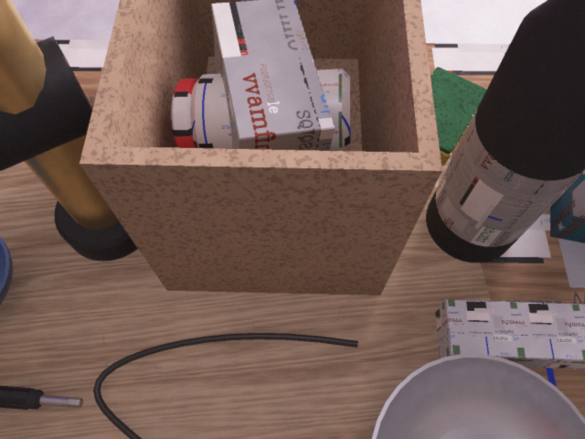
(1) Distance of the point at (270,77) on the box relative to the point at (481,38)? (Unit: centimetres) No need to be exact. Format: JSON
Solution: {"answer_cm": 153}
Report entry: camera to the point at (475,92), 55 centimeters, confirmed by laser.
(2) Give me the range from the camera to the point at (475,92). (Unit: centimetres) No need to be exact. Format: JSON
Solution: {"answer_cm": 55}
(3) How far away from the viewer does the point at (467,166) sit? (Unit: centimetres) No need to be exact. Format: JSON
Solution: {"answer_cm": 40}
